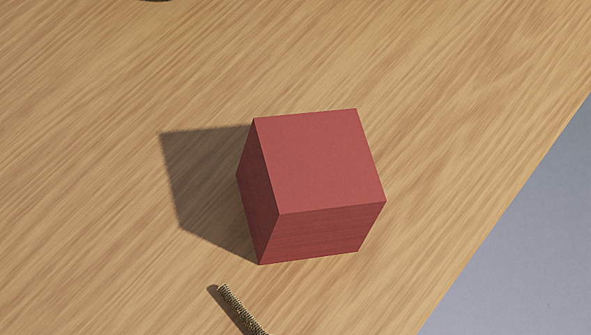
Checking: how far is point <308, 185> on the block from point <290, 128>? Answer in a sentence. My estimate is 32 mm.
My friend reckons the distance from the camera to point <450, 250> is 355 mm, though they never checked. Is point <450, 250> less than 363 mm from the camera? no
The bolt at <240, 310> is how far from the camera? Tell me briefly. Close to 497 mm.
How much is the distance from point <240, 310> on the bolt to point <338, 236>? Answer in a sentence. My estimate is 60 mm.
